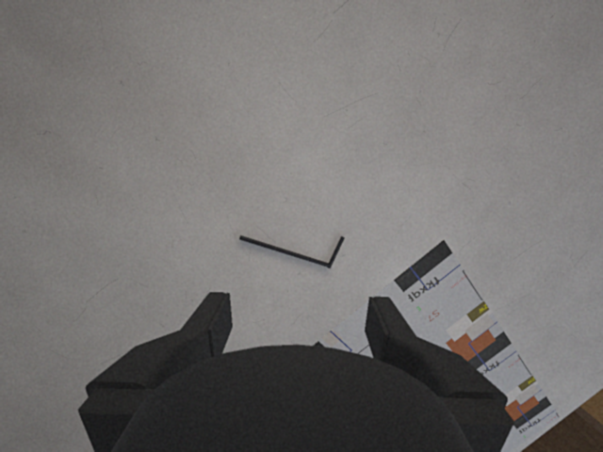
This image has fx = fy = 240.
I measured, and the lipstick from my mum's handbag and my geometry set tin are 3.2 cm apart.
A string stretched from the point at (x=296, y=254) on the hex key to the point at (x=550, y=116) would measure 18.8 cm.
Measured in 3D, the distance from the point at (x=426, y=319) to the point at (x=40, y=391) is 27.5 cm.
